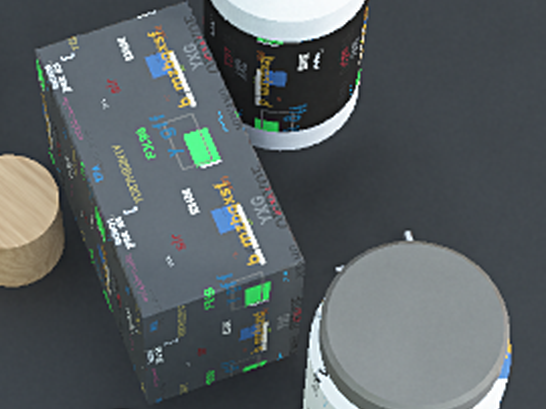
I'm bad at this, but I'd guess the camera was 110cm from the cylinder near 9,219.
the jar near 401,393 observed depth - 66.6cm.
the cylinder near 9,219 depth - 80.5cm.
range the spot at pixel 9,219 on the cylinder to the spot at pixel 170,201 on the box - 8.2cm.
